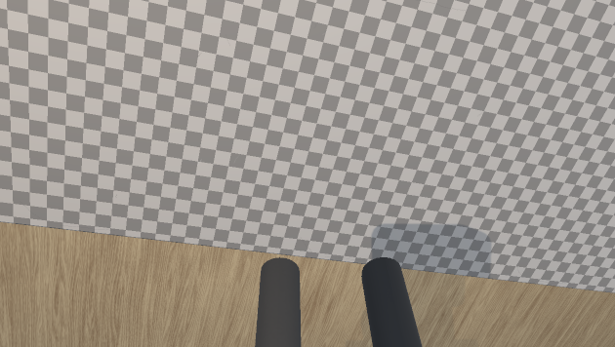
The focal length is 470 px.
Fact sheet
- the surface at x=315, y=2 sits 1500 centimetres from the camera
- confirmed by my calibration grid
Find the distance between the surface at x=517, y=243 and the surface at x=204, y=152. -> 24.5 centimetres
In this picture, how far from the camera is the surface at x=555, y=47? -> 29.5 centimetres
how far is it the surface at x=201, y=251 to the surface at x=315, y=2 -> 95.9 centimetres
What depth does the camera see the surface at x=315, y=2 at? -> 1500 centimetres can't be right. It looks like about 25.8 centimetres.
